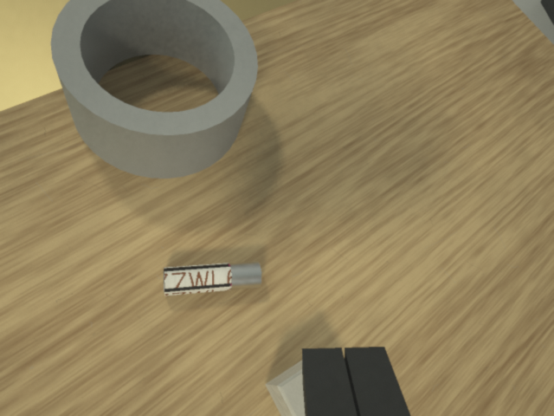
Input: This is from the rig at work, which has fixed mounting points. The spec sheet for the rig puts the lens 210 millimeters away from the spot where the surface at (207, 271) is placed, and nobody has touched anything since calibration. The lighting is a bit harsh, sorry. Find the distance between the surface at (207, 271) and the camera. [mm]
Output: 210 millimeters
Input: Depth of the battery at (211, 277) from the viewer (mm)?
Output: 209 millimeters
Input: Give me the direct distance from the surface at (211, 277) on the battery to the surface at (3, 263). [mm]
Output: 102 millimeters
